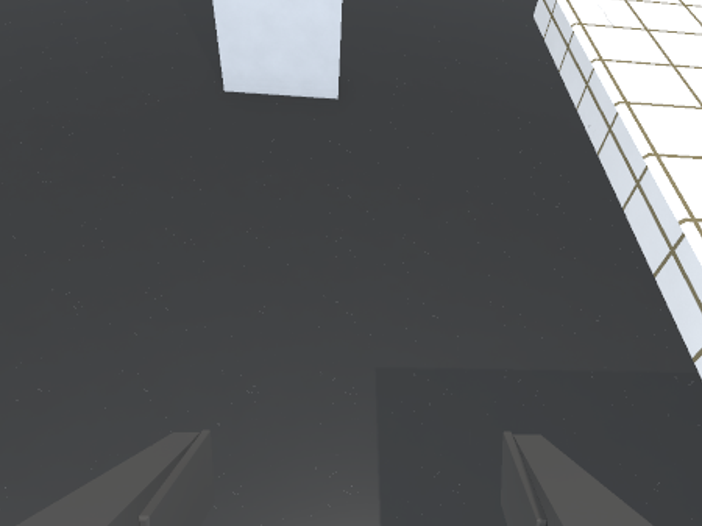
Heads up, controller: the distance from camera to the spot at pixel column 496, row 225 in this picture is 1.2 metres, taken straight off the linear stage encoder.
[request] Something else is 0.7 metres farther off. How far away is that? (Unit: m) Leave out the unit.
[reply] 1.9
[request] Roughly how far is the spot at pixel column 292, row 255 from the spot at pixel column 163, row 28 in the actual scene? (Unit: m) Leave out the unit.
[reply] 0.97
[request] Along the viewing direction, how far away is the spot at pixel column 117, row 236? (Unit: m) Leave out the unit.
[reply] 1.12
